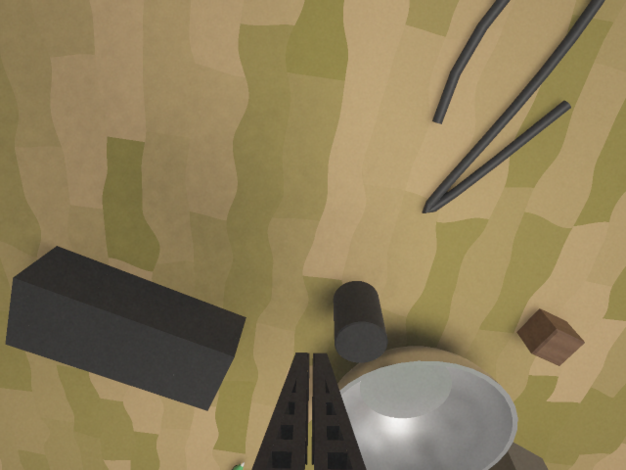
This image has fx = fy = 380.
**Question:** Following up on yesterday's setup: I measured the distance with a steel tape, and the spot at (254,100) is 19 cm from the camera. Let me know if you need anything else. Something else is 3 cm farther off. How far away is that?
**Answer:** 22 cm

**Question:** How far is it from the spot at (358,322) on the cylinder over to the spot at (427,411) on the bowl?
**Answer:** 13 cm

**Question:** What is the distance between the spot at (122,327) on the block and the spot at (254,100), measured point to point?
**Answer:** 14 cm

